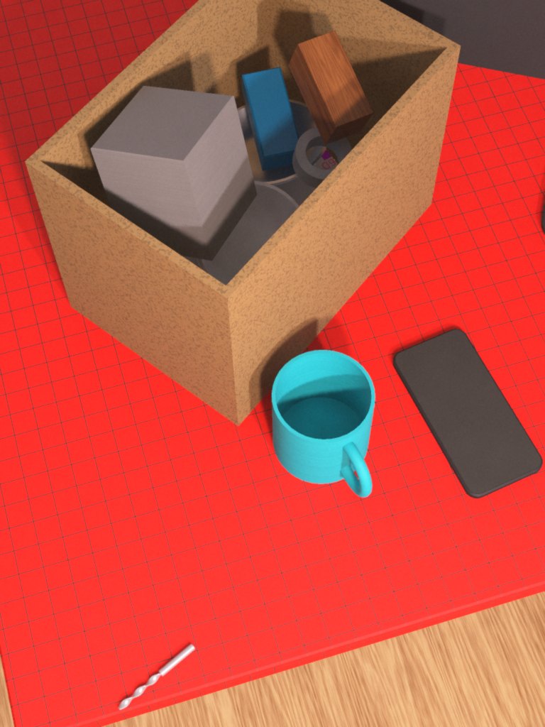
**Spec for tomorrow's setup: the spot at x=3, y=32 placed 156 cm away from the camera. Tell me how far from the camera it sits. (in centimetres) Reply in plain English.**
About 126 cm from the camera.

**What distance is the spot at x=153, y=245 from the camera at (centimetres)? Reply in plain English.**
The depth is 87 cm.

